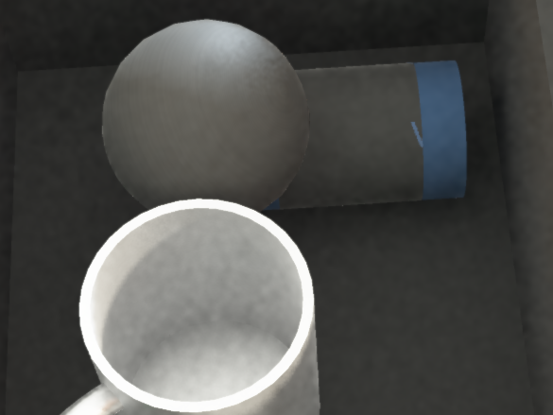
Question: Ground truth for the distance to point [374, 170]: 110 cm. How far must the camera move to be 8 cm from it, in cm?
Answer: 102 cm.

